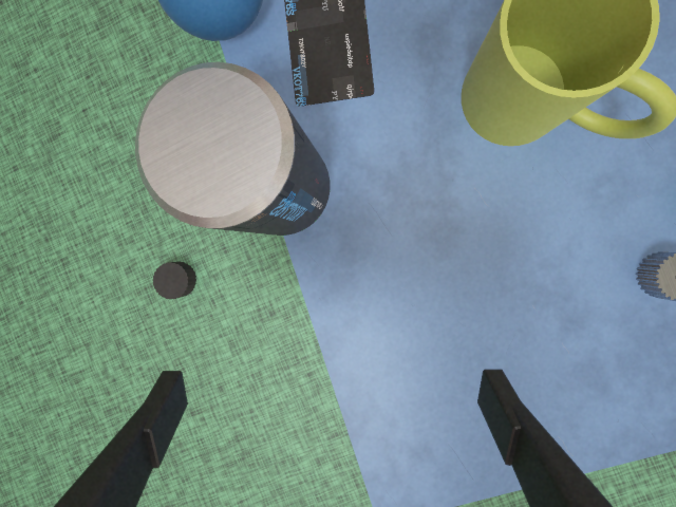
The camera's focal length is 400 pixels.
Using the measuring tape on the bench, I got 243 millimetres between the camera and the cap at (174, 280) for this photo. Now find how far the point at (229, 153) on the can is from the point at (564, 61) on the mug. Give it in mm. 190
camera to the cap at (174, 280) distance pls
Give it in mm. 243
